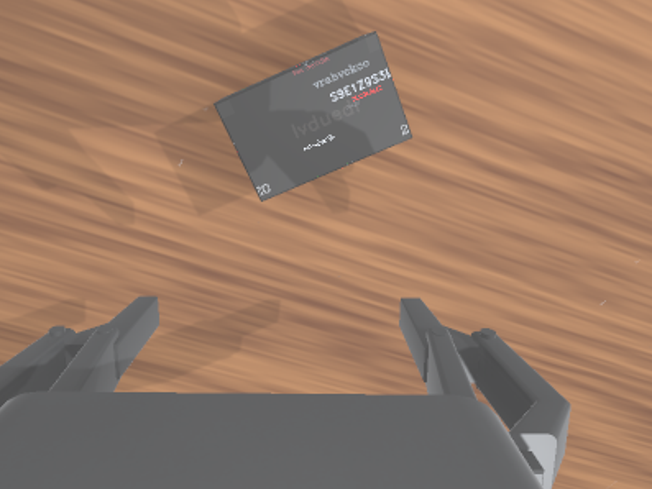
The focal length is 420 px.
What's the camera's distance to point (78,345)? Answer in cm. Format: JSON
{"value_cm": 13}
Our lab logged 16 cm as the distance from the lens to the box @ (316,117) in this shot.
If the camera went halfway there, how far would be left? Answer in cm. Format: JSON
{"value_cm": 8}
